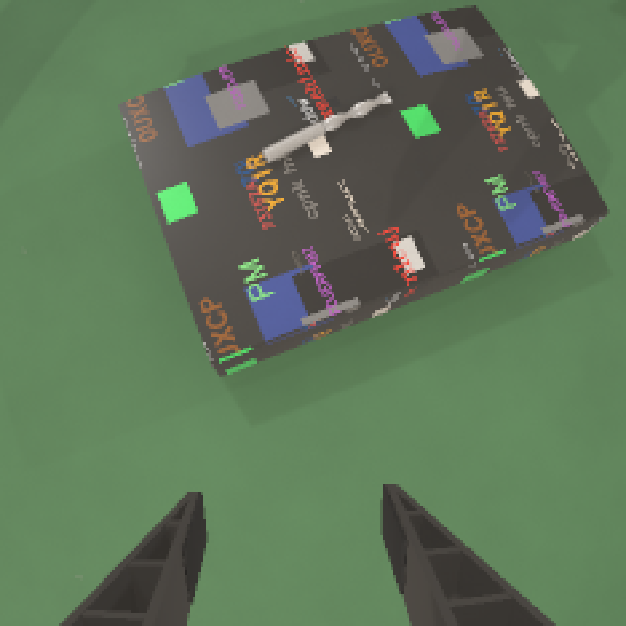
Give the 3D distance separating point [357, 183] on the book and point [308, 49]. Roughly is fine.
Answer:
0.07 metres.
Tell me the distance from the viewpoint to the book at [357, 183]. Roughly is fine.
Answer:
0.22 metres.
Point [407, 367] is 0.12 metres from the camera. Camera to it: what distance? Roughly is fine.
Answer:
0.12 metres.
